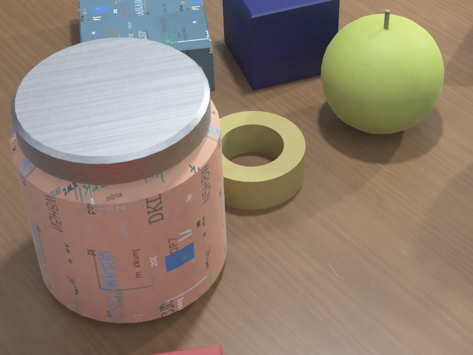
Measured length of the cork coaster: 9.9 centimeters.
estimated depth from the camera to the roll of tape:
47.7 centimeters
